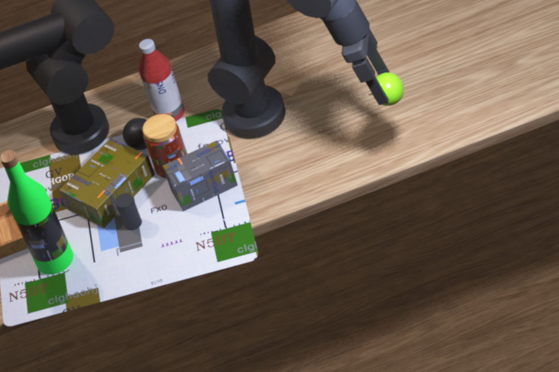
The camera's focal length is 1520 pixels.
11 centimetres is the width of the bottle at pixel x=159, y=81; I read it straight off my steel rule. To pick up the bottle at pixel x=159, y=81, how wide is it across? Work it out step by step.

Actual span ≈ 11.0 cm, as given
There's nothing to calculate: the width is 11.0 cm.
